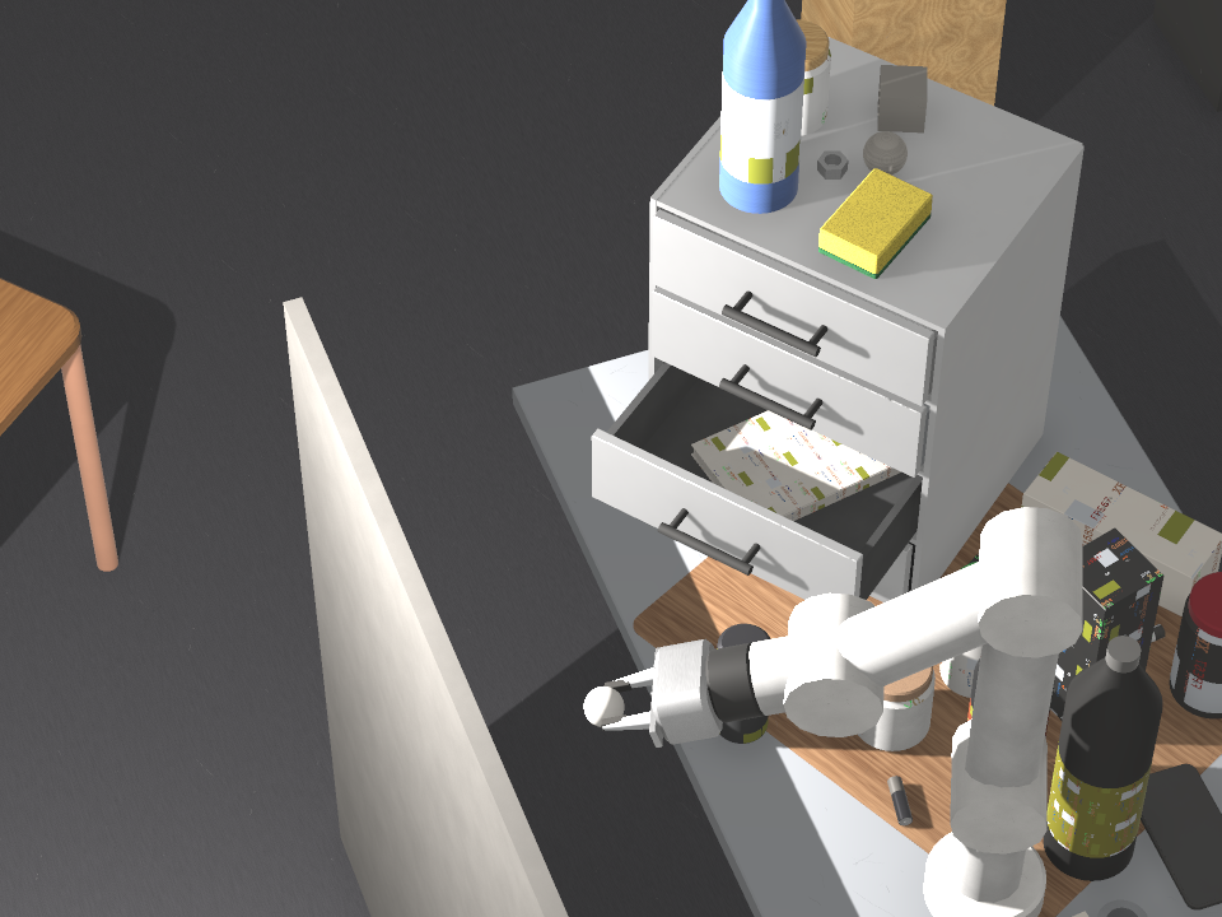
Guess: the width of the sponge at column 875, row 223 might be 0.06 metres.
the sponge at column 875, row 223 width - 0.07 metres
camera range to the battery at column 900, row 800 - 3.4 metres
